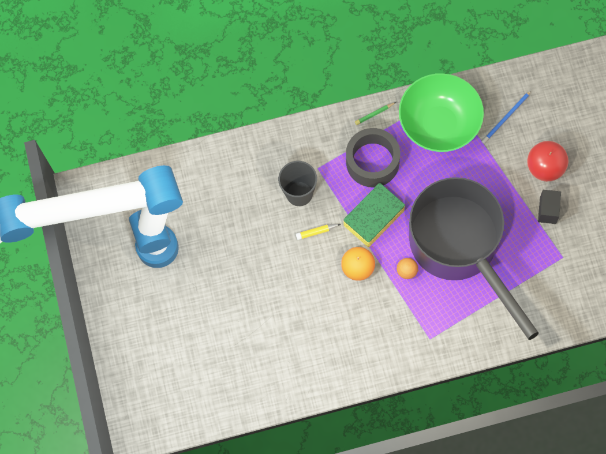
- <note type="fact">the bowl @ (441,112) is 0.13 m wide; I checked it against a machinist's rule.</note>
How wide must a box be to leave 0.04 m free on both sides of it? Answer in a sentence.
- That comes to 0.21 m.
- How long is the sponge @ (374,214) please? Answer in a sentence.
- The span of the sponge @ (374,214) along its longest direction is 0.09 m.
